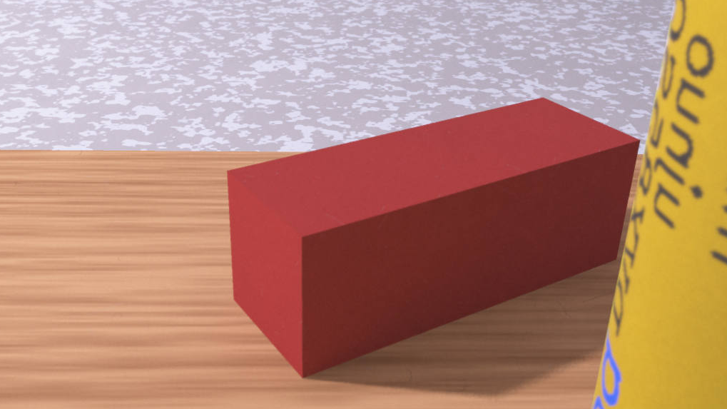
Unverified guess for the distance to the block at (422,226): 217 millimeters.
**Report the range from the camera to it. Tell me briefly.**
189 millimeters.

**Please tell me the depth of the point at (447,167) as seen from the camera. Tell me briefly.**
About 202 millimeters.

